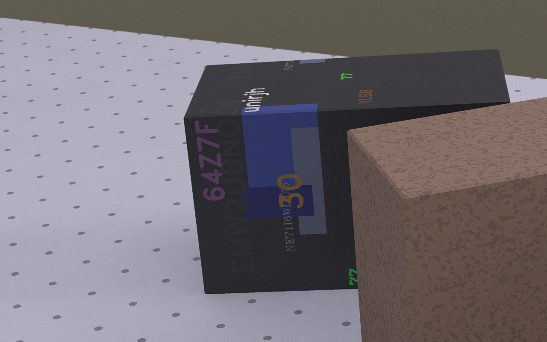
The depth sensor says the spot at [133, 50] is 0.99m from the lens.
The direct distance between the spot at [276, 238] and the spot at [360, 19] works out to 3.26m.
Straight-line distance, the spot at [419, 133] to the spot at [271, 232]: 0.13m.
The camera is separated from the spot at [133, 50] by 0.99m.
